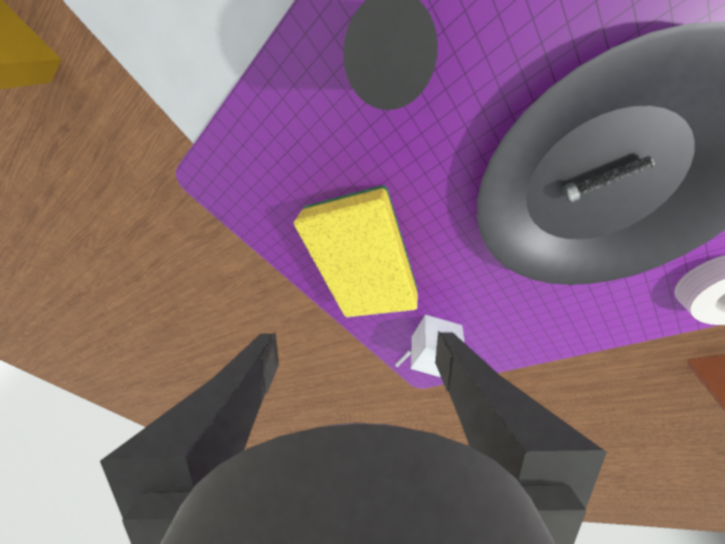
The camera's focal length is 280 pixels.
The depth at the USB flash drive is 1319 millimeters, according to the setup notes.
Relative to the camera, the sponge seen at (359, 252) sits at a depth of 223 millimeters.
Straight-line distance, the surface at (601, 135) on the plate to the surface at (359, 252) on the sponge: 169 millimeters.
